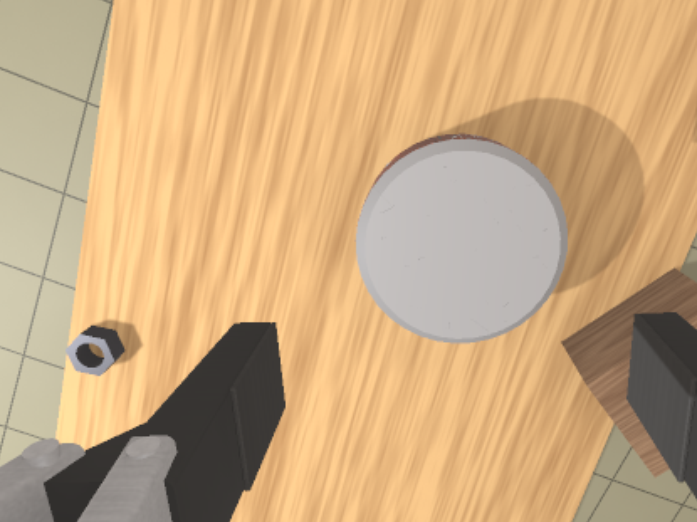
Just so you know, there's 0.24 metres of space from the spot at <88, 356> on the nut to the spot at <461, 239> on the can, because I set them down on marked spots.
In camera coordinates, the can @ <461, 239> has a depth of 0.26 metres.
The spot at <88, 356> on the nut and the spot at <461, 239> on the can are 0.24 metres apart.
